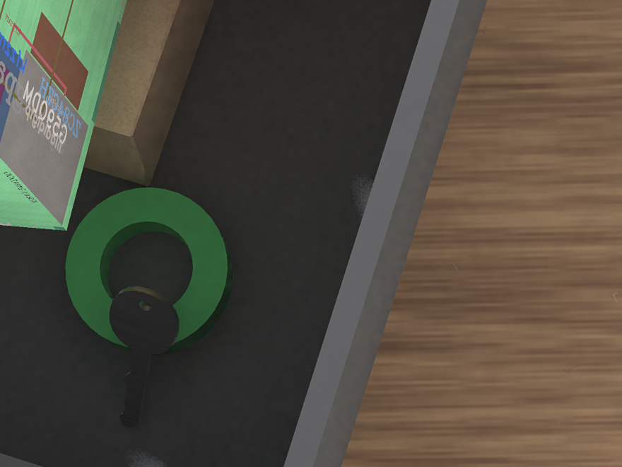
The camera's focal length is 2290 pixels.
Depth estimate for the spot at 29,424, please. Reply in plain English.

Somewhere near 791 millimeters.

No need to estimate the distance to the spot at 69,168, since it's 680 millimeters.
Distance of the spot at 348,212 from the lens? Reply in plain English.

The depth is 776 millimeters.

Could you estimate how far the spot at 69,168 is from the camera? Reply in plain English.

The depth is 680 millimeters.

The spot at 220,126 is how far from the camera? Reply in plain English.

784 millimeters from the camera.

